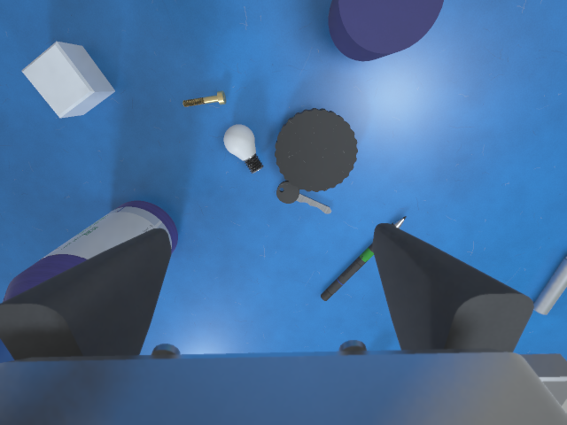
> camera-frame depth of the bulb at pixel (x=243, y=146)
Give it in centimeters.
22.4 centimeters
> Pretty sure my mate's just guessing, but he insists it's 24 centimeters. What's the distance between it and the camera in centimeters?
22.4 centimeters
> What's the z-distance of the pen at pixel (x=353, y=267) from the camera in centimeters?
27.6 centimeters
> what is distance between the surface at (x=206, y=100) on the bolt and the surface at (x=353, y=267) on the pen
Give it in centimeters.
18.3 centimeters
